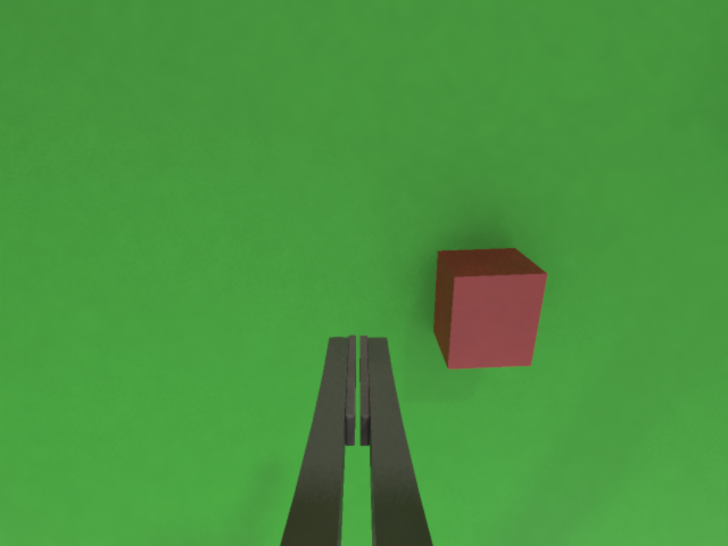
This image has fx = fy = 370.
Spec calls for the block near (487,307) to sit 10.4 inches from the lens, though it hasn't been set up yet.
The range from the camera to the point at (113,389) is 9.2 inches.
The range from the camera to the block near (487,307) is 7 inches.
